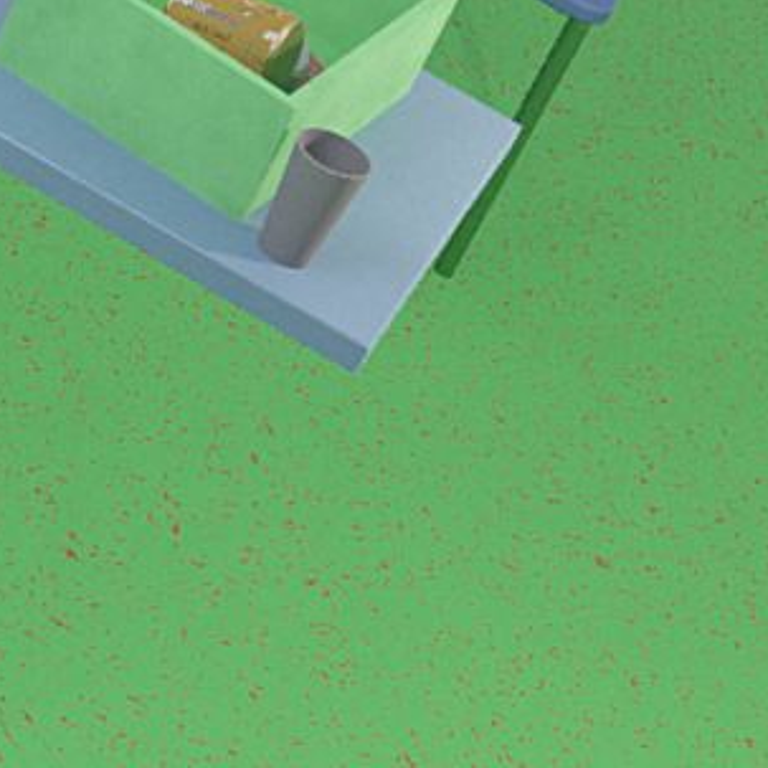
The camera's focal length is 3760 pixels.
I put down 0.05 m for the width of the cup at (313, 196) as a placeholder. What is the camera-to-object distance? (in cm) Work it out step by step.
Actual span ≈ 5.7 cm
Endpoints: (282, 180), (339, 218)
Span in pixels = √((339 - 282)² + (218 - 180)²) = 69 px
Distance from the camera = focal length × actual span / span in pixels = 3760 × 5.7 / 69 = 310.6 cm
